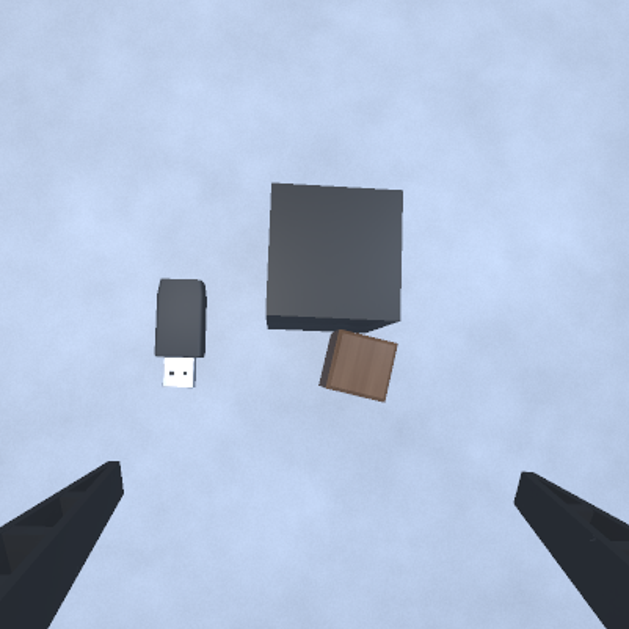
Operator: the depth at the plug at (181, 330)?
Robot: 13.4 centimetres
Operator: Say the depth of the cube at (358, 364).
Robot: 12.8 centimetres
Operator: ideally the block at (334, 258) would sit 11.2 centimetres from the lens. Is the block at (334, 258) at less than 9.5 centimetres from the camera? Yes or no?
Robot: no
